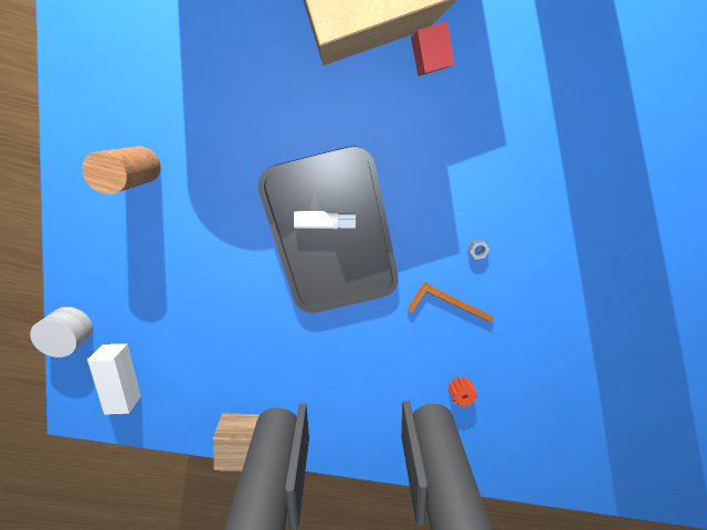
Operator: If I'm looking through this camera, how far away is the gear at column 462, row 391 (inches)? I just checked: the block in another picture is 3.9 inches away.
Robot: Measured from the camera, the gear at column 462, row 391 is 15.5 inches away.
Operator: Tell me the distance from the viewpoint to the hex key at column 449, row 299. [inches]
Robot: The camera sees the hex key at column 449, row 299 at a depth of 14.5 inches.
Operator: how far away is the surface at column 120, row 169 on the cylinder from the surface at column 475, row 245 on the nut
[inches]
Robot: The vector from the surface at column 475, row 245 on the nut to the surface at column 120, row 169 on the cylinder has a length of 11.5 inches.
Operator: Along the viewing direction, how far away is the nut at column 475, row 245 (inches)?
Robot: In camera coordinates, the nut at column 475, row 245 has a depth of 13.7 inches.
